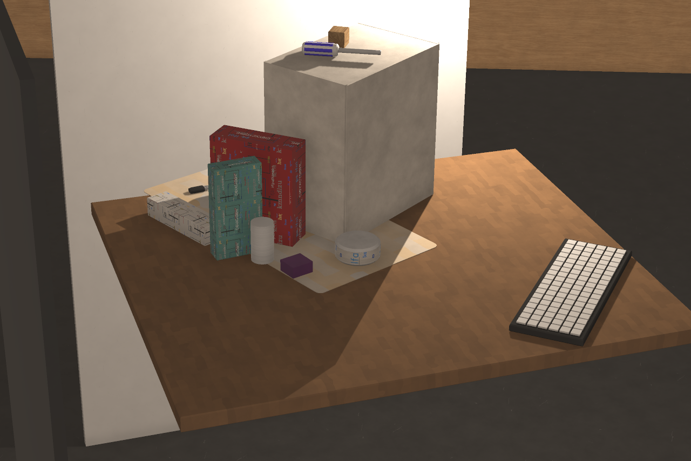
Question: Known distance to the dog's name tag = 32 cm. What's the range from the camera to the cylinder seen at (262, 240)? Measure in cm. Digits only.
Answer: 274

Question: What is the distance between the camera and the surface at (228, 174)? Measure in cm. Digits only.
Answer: 271

